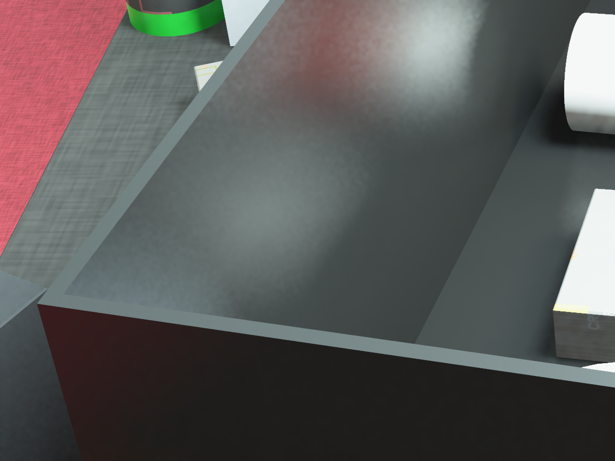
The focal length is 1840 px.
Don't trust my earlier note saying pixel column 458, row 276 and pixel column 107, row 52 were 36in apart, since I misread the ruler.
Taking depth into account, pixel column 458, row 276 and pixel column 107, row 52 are 13in apart.
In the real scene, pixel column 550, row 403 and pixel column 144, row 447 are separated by 5in, point to point.
